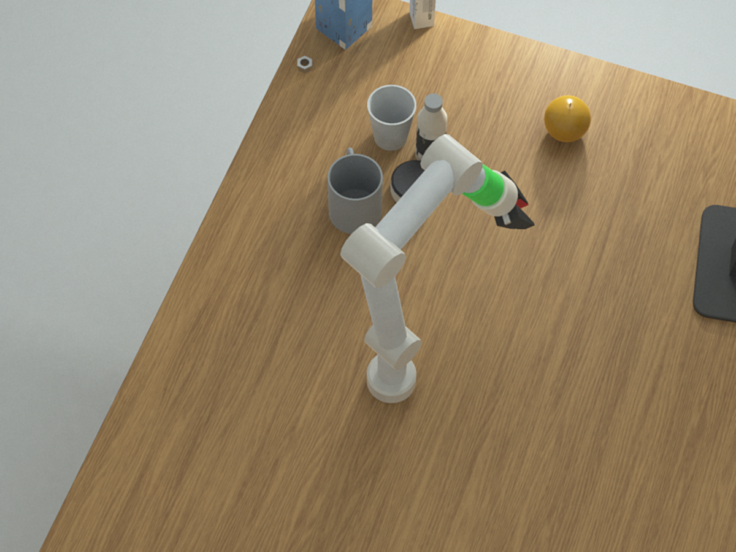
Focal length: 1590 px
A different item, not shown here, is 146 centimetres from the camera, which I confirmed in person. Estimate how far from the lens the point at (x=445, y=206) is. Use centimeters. 274 centimetres
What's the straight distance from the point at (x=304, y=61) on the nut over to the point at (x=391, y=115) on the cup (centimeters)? 20 centimetres
